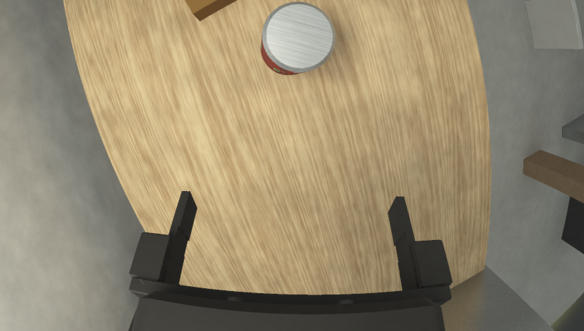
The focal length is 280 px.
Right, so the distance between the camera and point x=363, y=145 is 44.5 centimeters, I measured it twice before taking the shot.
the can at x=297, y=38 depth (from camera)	27.4 centimeters
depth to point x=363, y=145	44.5 centimeters
